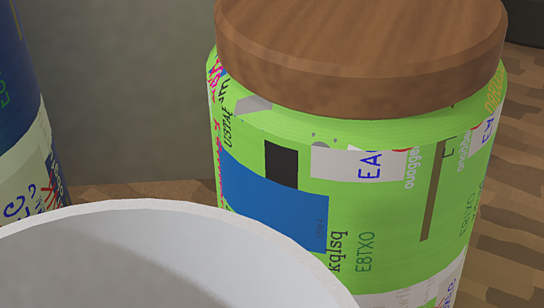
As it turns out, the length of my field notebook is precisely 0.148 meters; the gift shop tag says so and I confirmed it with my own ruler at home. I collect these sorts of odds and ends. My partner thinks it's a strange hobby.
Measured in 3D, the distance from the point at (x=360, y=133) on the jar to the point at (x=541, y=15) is 0.273 meters.
